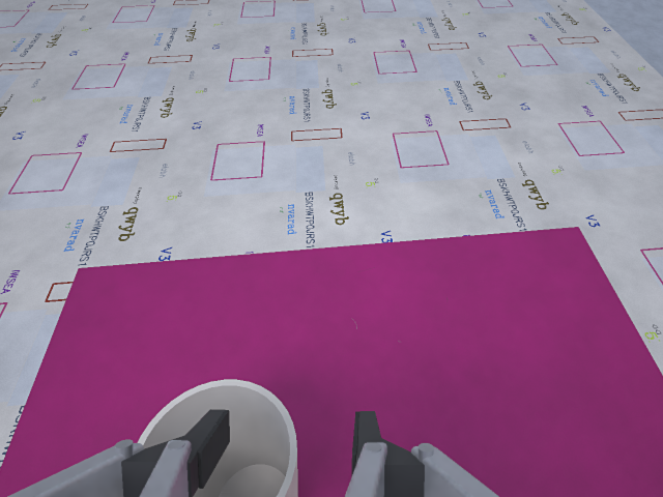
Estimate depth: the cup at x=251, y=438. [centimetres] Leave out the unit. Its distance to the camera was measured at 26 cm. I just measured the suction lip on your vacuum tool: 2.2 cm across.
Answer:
26
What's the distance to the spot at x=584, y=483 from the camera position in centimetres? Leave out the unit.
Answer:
26.4
